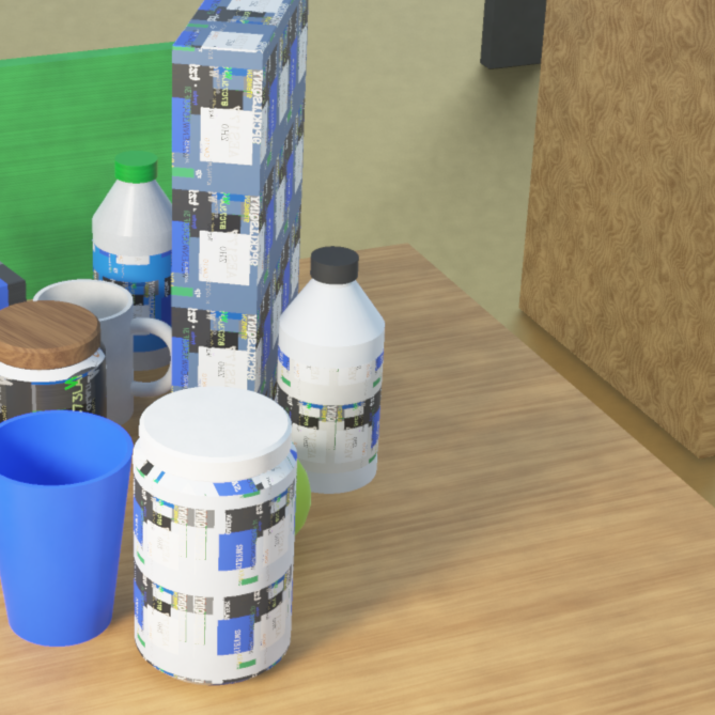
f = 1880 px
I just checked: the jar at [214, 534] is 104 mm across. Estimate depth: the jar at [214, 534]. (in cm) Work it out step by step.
Real size ≈ 10.4 cm (from the question)
Opposite edges: (134, 535), (293, 535)
Size in pixels = 293 − 134 = 159 px
Depth = focal length × real size / size in pixels = 1880 × 10.4 / 159 = 123.0 cm
